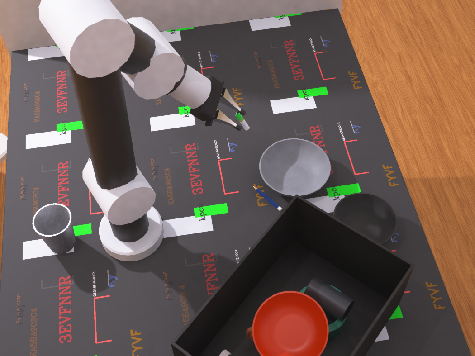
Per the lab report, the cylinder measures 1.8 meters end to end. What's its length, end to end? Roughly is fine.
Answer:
It looks closer to 0.1 meters, so I'd double-check that 1.8 meters.
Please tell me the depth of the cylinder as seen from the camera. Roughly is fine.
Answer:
1.3 meters
